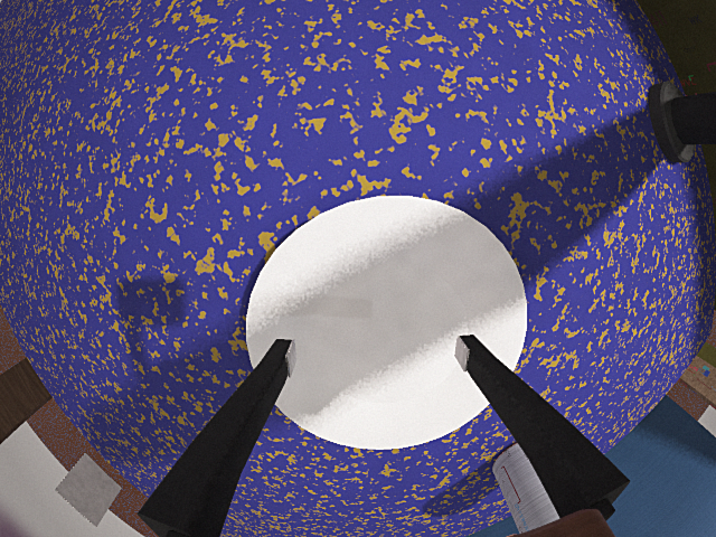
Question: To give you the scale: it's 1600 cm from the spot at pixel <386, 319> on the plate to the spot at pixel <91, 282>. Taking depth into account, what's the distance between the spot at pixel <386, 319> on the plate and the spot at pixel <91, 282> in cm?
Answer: That 1600 cm doesn't fit this picture. I'd estimate 27 cm.

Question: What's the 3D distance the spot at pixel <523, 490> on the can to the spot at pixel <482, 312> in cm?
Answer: 19 cm or so.

